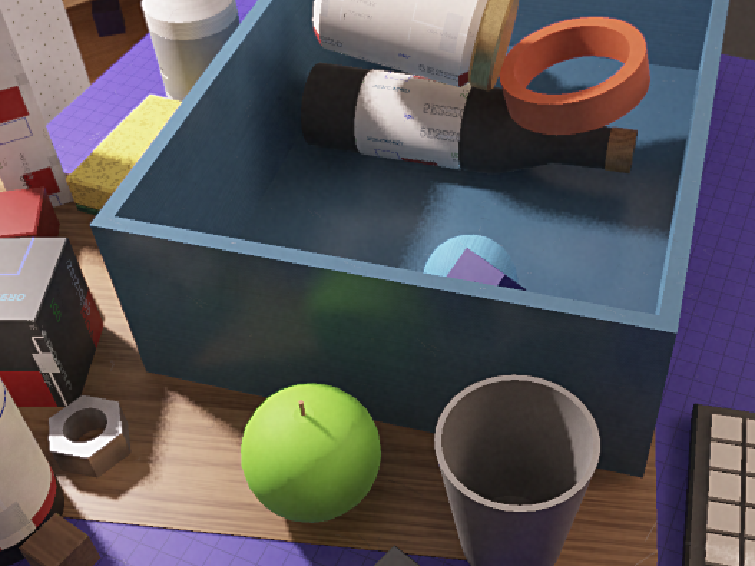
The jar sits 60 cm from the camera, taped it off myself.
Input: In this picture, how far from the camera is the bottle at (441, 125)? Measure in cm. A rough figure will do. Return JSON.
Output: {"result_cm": 68}
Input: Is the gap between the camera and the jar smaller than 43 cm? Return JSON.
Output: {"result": false}
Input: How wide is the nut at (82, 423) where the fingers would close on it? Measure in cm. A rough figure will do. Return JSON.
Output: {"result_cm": 4}
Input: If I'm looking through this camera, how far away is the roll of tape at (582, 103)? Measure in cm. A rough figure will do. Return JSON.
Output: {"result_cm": 61}
